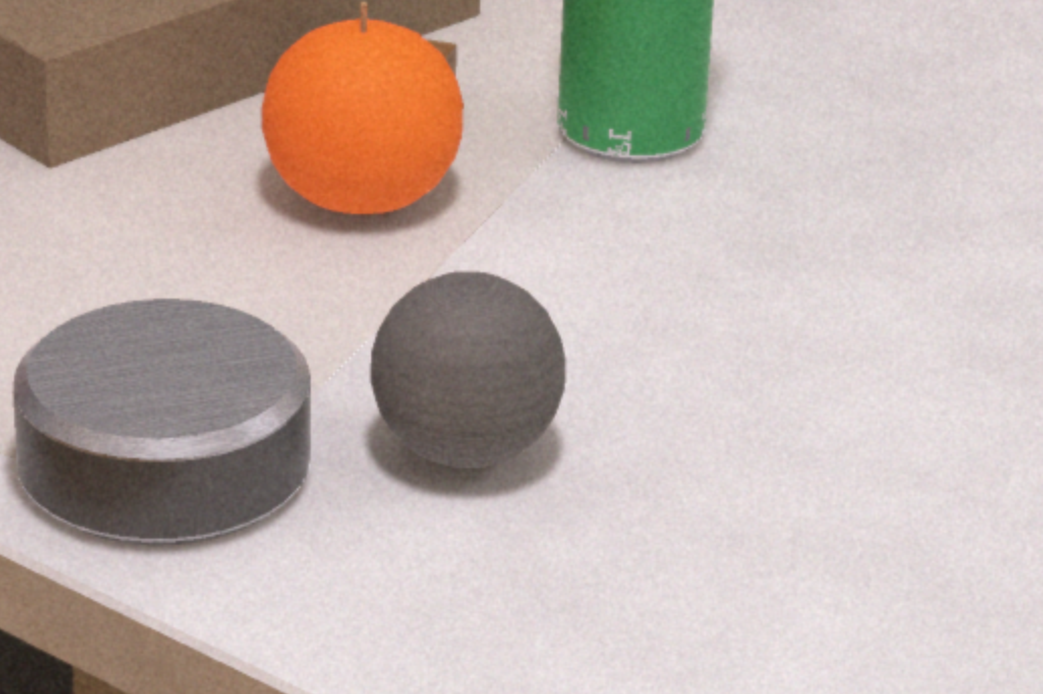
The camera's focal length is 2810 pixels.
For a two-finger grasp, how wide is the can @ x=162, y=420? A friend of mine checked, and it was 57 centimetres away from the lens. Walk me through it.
Depth = 57.0 cm (from the question)
Edges: (15, 421), (309, 421)
Span in the image = 309 - 15 = 294 px
Actual span = depth * span in the image / focal length = 57.0 * 294 / 2810 = 6.0 cm
